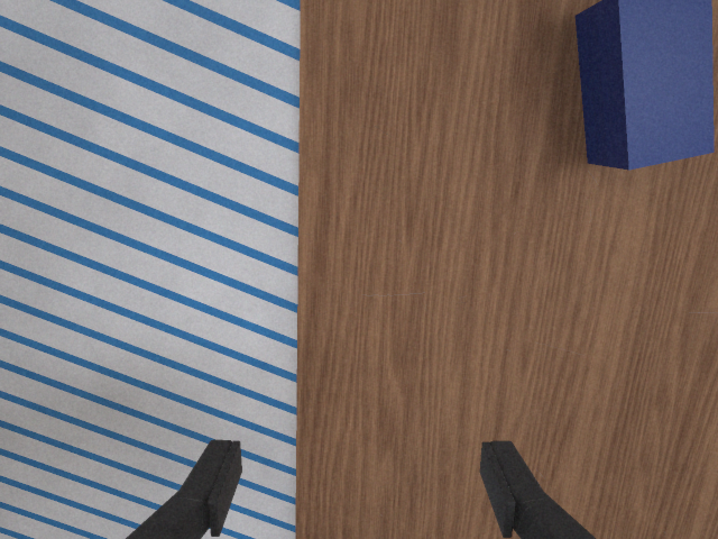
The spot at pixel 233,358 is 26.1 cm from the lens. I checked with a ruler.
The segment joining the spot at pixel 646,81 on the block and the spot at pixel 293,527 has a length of 29.2 cm.
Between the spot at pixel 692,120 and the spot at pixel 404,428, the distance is 19.6 cm.
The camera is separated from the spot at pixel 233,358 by 26.1 cm.
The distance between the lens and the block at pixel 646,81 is 17.8 cm.
